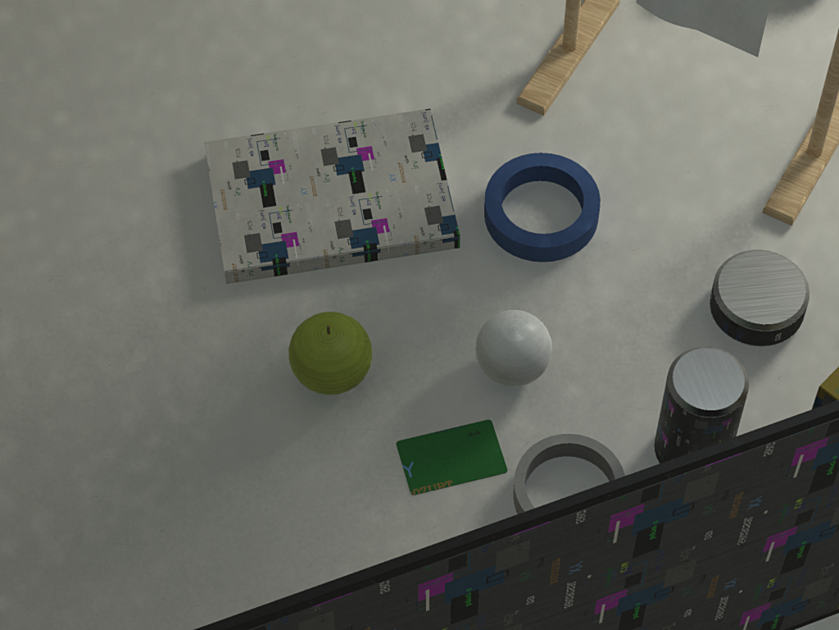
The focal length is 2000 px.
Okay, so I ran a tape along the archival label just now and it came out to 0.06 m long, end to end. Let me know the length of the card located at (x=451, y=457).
approximately 0.09 m

